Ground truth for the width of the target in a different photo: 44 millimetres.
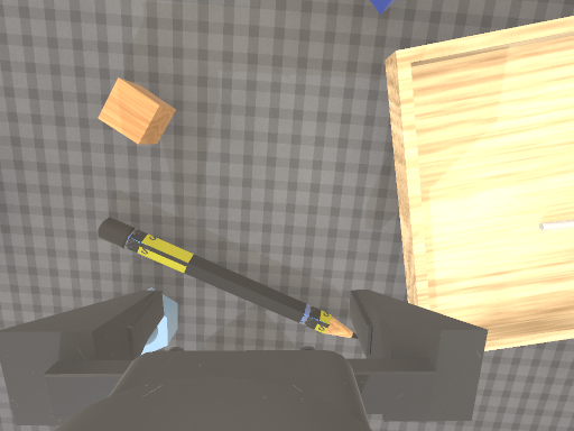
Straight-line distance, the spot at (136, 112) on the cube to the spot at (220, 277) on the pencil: 77 millimetres.
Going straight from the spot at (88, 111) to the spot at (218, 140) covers 57 millimetres.
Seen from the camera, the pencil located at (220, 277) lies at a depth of 141 millimetres.
